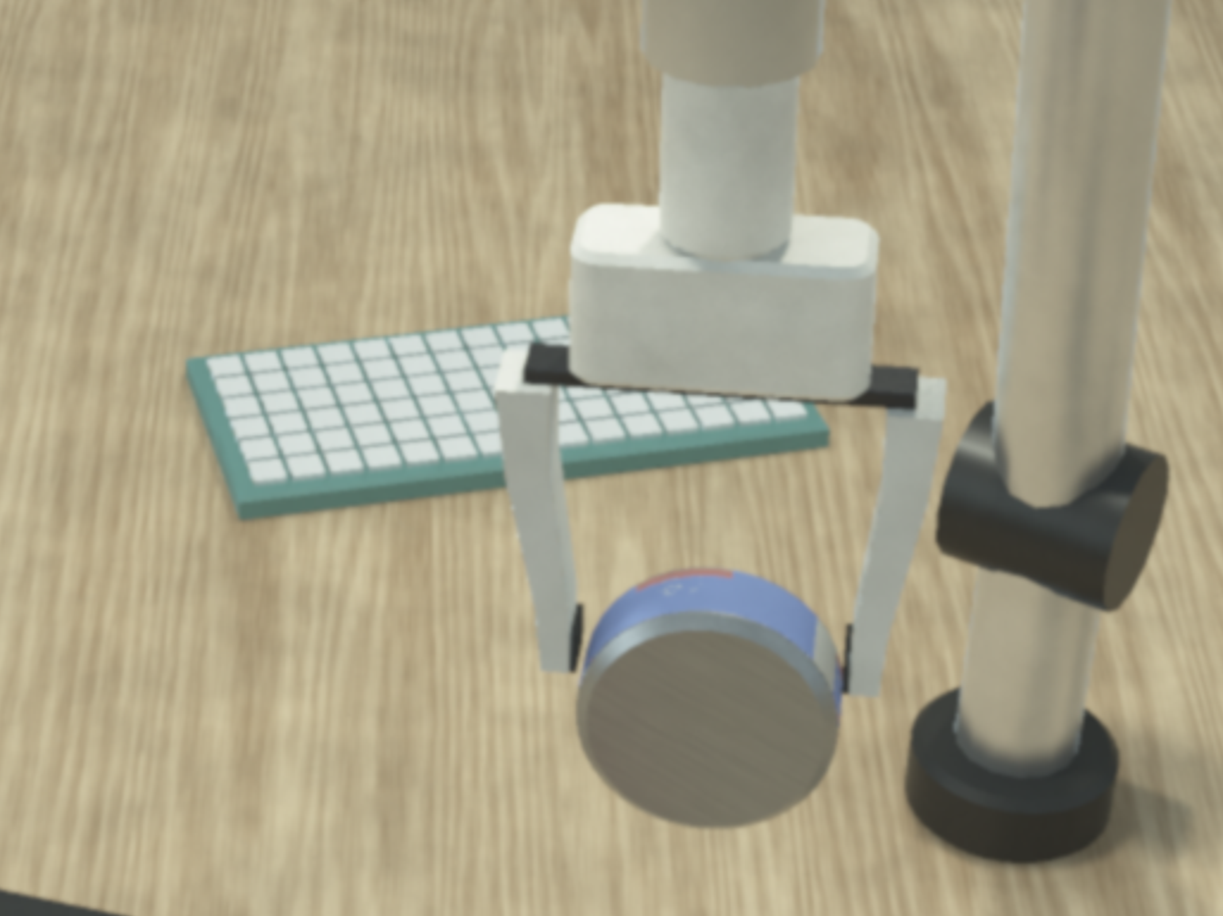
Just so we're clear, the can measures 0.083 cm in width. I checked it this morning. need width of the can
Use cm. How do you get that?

0.083 cm can't be right, so I'll go by the picture.
Depth ≈ 112.2 cm
Opposite edges: (582, 677), (838, 719)
Apparent size = √((838 − 582)² + (719 − 677)²) = 259 px
Focal length ≈ 3510 px
True size = depth × apparent size ÷ focal length = 112.2 × 259 ÷ 3510 = 8.3 cm
